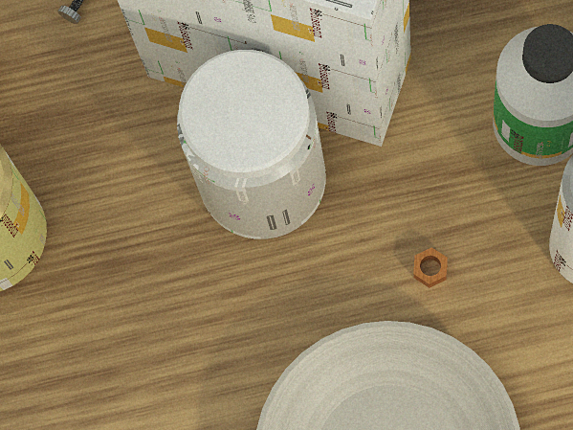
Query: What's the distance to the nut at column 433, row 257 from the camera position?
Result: 46.8 inches
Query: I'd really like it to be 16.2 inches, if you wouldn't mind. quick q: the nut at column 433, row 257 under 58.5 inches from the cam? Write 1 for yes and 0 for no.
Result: 1
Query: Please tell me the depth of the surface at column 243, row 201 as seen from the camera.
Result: 44.3 inches
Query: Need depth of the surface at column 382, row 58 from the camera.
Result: 43.4 inches
